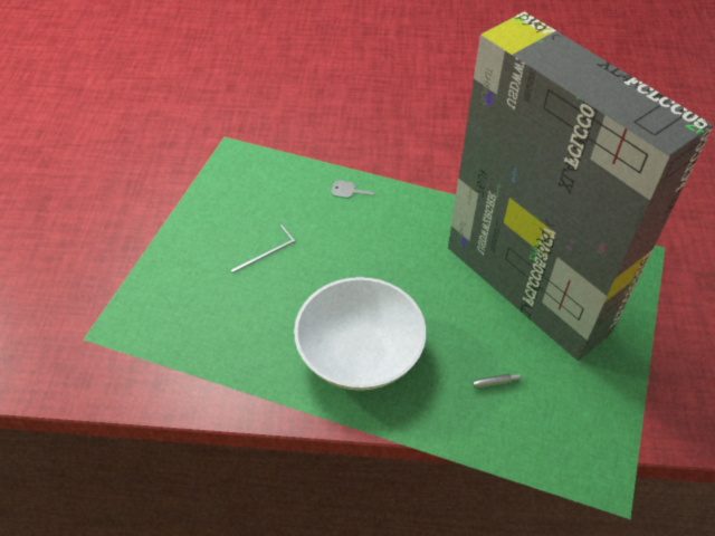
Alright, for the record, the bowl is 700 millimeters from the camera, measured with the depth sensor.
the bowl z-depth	700 millimeters
